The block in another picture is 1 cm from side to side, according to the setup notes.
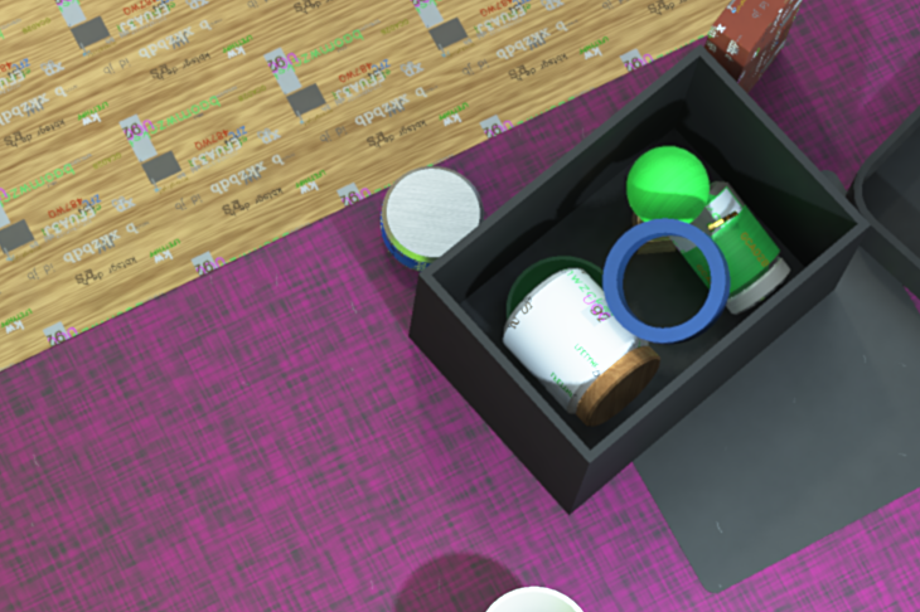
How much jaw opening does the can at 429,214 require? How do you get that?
Depth ≈ 280.0 cm
Edges: (386, 243), (465, 179)
Apparent size = sqrt((465 - 386)^2 + (243 - 179)^2) = 102 px
Focal length ≈ 3390 px
True size = depth * apparent size / focal length = 280.0 * 102 / 3390 = 8.4 cm
